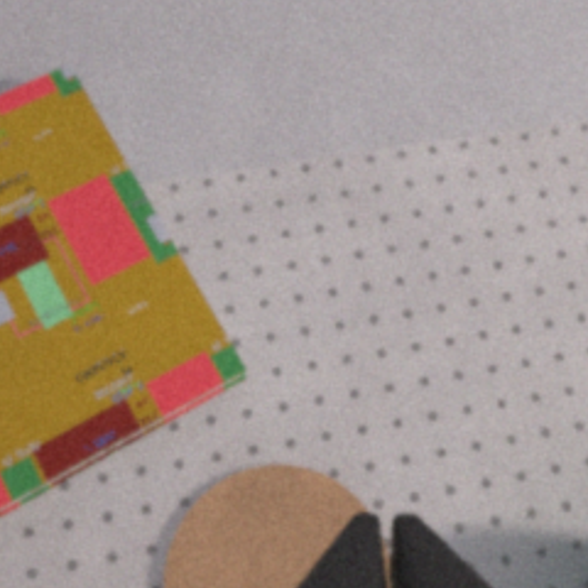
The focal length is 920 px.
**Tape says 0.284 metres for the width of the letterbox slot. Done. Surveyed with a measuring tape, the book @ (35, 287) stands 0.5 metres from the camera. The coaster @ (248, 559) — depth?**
0.478 metres

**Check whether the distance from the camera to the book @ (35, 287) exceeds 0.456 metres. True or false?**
True

